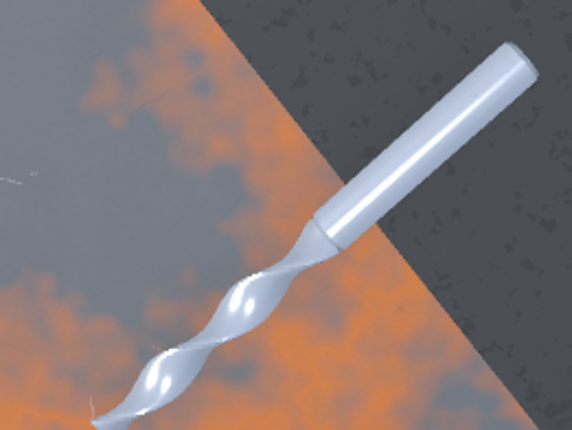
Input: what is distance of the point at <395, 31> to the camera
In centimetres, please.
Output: 18.5 cm
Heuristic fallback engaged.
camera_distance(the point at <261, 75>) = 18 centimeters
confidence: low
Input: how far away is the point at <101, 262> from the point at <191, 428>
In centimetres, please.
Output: 3.7 cm
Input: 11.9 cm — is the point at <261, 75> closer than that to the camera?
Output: Nope
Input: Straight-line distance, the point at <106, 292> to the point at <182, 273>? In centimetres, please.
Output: 1.5 cm
